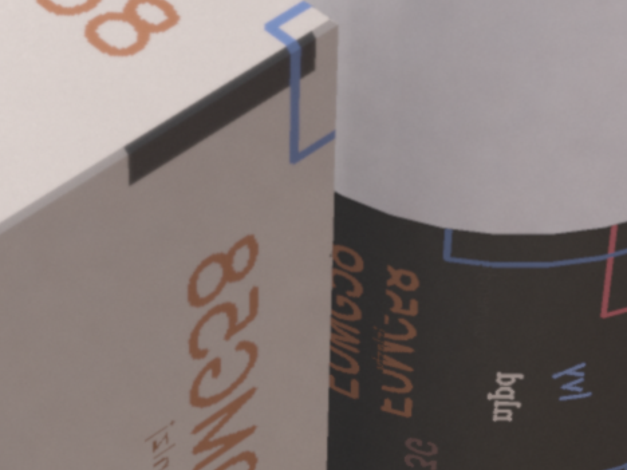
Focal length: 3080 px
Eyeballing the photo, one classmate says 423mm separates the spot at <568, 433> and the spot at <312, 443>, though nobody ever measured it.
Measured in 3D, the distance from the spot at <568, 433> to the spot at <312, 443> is 55mm.
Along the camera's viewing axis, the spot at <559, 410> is 464mm out.
